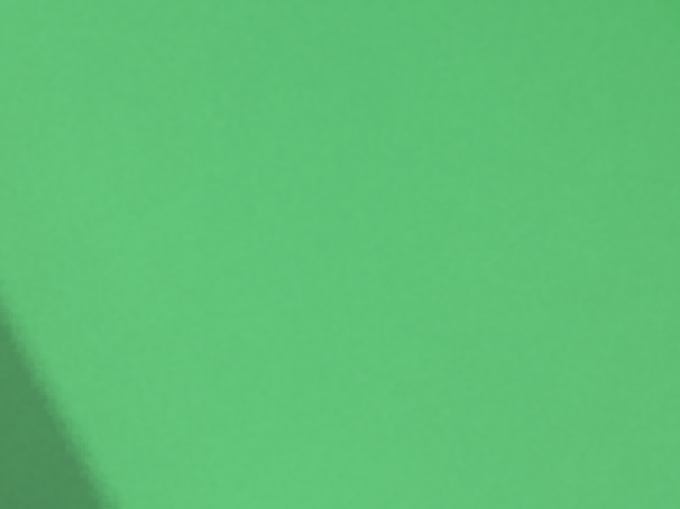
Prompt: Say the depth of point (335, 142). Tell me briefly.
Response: Point (335, 142) has a depth from the camera of 445 mm.

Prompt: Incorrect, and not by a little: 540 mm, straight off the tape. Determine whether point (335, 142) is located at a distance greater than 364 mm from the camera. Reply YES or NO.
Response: YES

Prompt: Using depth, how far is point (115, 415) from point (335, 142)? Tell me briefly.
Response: Point (115, 415) and point (335, 142) are 67 mm apart.

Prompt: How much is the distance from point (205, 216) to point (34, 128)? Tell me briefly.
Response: The segment joining point (205, 216) and point (34, 128) has a length of 37 mm.

